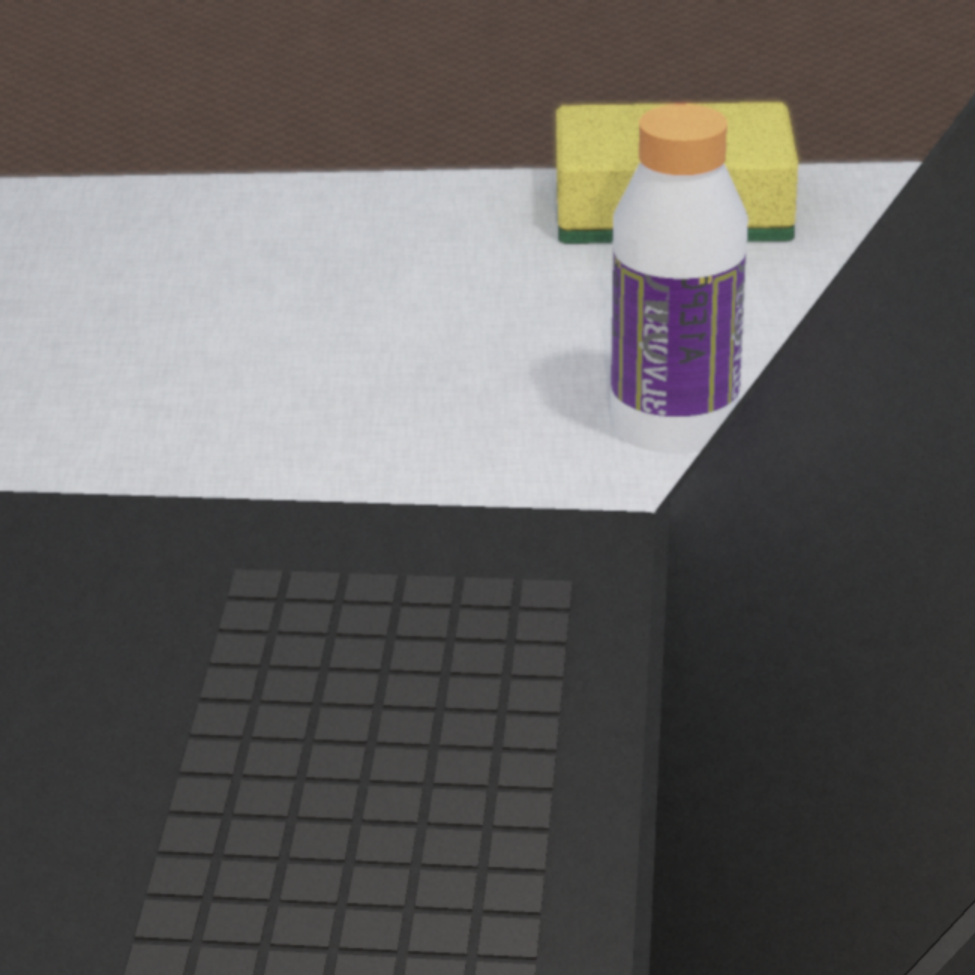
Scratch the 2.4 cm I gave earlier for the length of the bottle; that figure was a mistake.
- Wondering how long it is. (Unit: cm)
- Roughly 12.3 cm.
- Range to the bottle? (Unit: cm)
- Around 100.2 cm.
